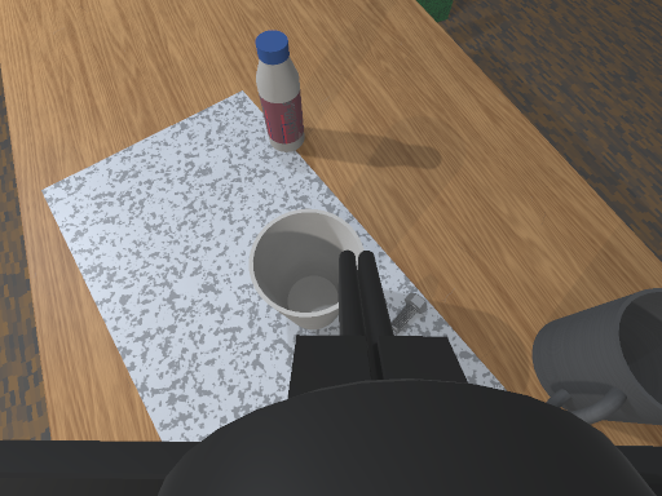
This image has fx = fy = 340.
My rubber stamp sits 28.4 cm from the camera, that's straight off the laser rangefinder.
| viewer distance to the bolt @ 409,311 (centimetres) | 32.4 |
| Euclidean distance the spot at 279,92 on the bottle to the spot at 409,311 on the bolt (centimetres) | 25.1 |
